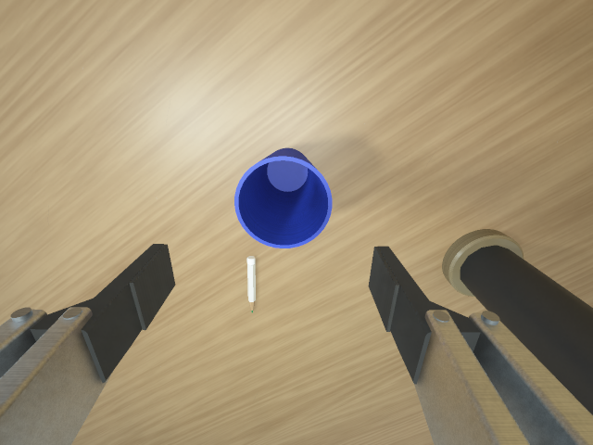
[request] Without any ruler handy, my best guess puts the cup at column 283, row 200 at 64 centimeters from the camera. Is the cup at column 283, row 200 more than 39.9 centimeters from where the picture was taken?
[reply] No.
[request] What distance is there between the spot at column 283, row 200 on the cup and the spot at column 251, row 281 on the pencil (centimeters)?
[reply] Measured point to point, the spot at column 283, row 200 on the cup and the spot at column 251, row 281 on the pencil are 12.7 centimeters apart.
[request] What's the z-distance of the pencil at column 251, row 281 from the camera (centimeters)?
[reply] The pencil at column 251, row 281 sits 35.6 centimeters from the camera.
